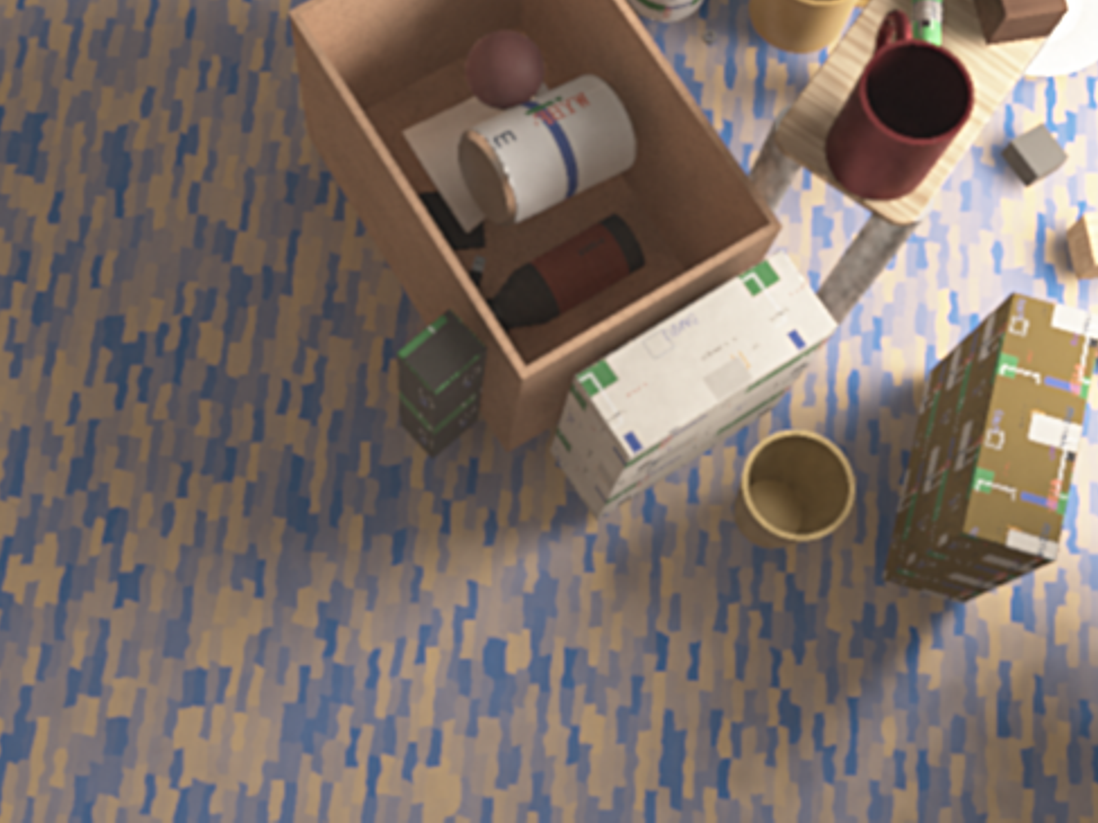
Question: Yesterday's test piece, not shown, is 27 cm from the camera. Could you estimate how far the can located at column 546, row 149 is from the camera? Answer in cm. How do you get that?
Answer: Actual span ~ 7.1 cm
Edge pixels: (526, 103), (570, 195)
Span in the image = sqrt((570 - 526)**2 + (195 - 103)**2) = 102 px
Focal length ~ 1790 px
Depth = focal length * actual span / span in the image = 1790 * 7.1 / 102 = 124.6 cm
